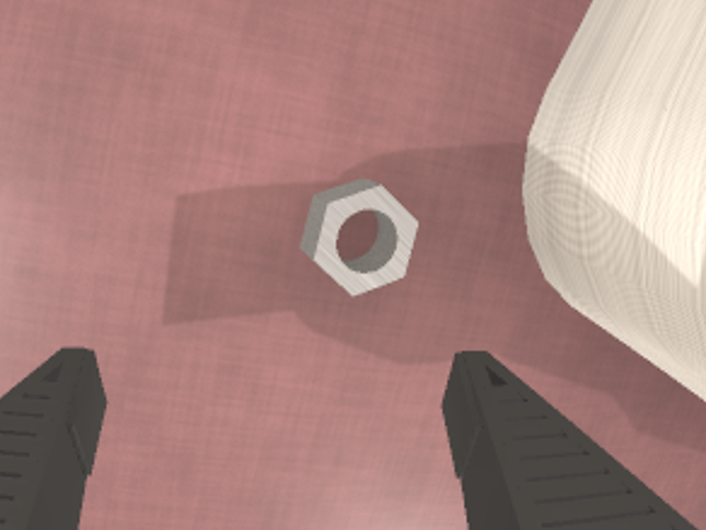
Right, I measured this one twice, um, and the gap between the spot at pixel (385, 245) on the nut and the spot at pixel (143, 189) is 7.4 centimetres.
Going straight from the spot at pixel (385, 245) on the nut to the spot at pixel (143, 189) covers 7.4 centimetres.
